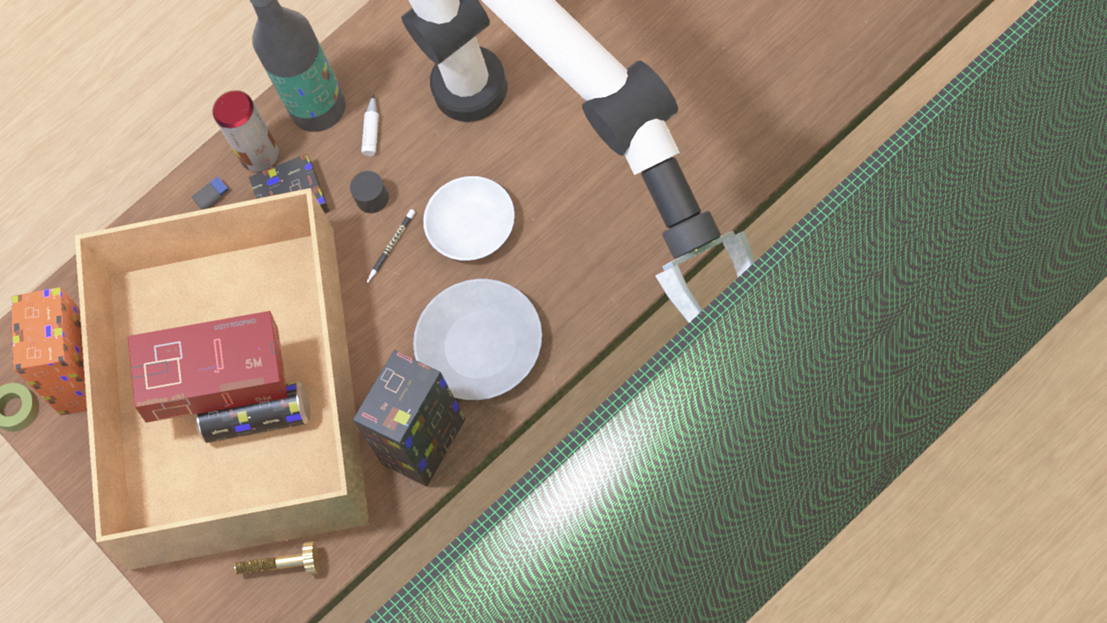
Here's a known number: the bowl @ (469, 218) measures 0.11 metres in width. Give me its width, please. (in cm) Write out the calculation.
True size ≈ 11.0 cm, as given
There's nothing to calculate: the width is 11.0 cm.
